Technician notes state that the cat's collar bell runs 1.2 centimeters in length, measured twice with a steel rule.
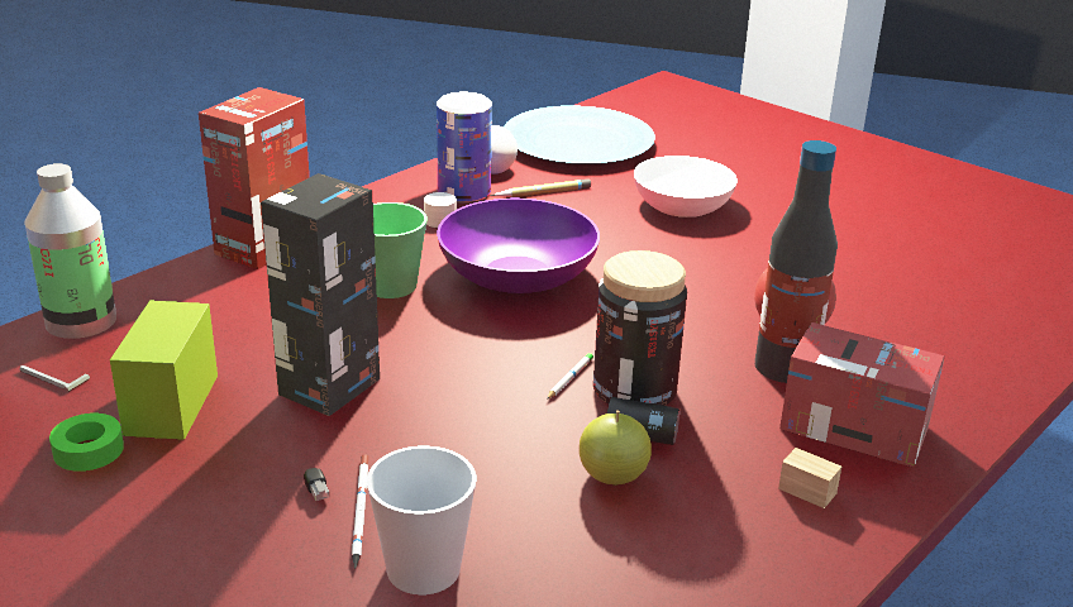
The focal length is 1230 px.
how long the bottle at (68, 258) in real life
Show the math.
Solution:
Distance ~ 117.8 cm
Edge pixels: (51, 164), (85, 336)
Apparent size = sqrt((85 - 51)**2 + (336 - 164)**2) = 175 px
True size = distance * apparent size / focal length = 117.8 * 175 / 1230 = 16.8 cm
